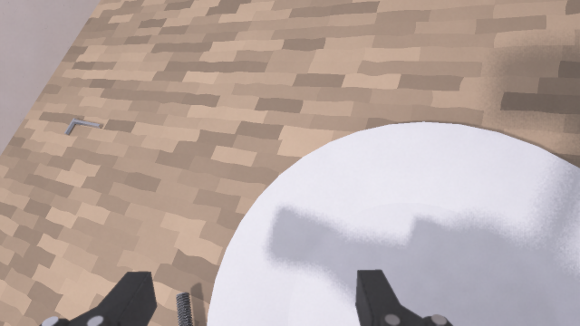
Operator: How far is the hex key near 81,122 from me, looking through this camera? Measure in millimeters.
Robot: Approximately 401 mm.
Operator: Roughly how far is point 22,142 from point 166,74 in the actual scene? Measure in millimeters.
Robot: Approximately 223 mm.
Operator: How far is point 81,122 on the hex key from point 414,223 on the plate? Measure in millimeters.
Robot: Approximately 381 mm.
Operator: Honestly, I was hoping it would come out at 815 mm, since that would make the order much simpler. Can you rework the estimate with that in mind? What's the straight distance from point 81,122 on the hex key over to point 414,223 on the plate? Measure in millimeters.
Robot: Approximately 381 mm.
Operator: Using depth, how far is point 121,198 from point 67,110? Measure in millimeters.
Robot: Approximately 188 mm.
